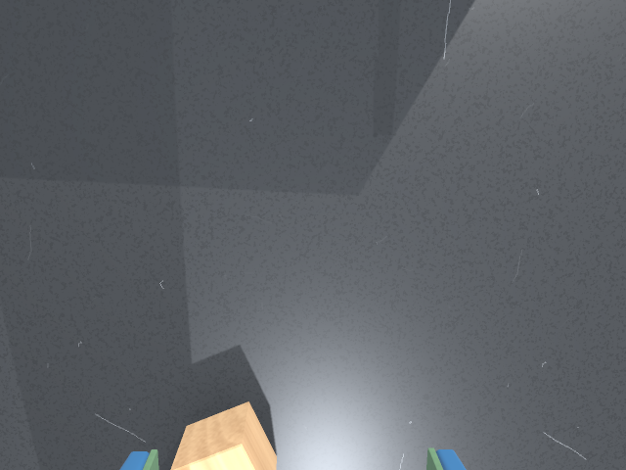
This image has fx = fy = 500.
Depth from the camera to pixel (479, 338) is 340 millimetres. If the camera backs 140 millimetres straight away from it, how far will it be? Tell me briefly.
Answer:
That would be 480 millimetres.
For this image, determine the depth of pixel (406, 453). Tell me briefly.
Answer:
The depth is 359 millimetres.
